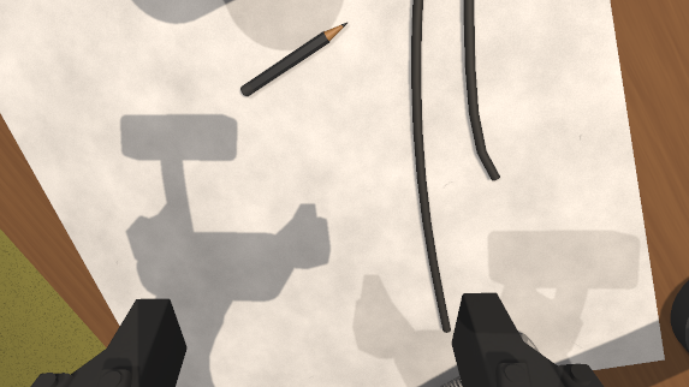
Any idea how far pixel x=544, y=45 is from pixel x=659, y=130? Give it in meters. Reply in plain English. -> As the crow flies, pixel x=544, y=45 to pixel x=659, y=130 is 0.092 m.
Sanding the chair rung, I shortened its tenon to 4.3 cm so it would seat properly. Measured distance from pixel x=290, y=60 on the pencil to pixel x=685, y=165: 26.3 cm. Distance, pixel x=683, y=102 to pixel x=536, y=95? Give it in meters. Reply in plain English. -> Measured in 3D, the distance from pixel x=683, y=102 to pixel x=536, y=95 is 0.086 m.
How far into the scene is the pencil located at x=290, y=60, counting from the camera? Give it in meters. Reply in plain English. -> The pencil located at x=290, y=60 has a depth from the camera of 0.289 m.
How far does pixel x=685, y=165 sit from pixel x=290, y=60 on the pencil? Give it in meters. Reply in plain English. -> The straight-line distance between pixel x=290, y=60 on the pencil and pixel x=685, y=165 is 0.263 m.
